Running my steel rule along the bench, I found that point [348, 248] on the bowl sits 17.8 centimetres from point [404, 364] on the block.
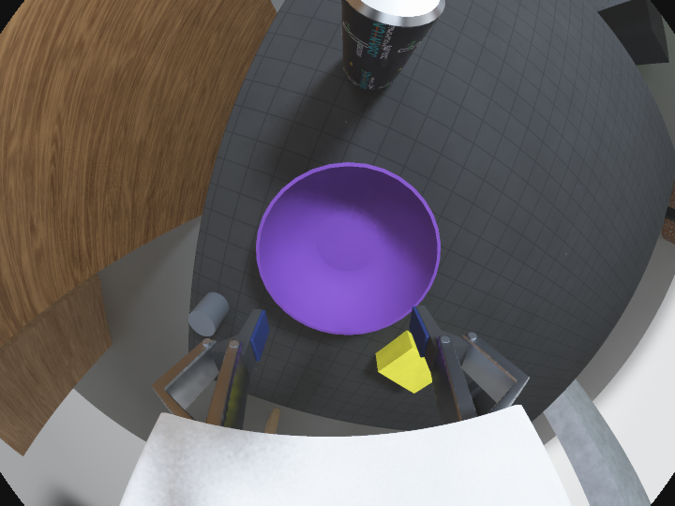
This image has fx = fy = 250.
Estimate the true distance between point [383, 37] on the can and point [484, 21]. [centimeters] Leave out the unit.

24

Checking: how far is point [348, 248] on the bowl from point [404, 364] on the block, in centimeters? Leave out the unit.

17.8

